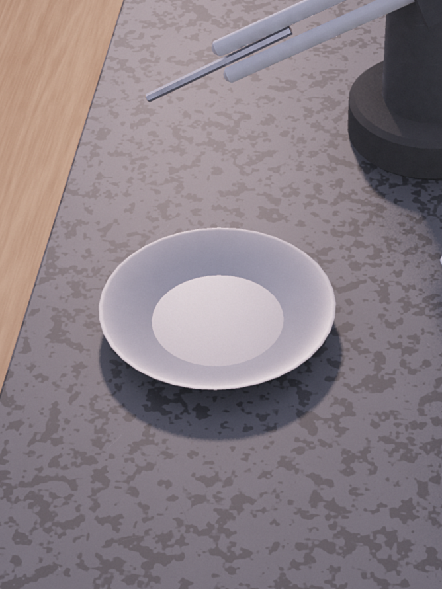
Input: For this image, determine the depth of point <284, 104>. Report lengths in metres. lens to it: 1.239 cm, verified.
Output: It looks closer to 1.239 meters, so I'd double-check that 1.239 cm.
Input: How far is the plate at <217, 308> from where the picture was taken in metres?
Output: 1.067 meters
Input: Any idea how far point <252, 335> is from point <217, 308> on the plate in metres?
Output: 0.035 meters
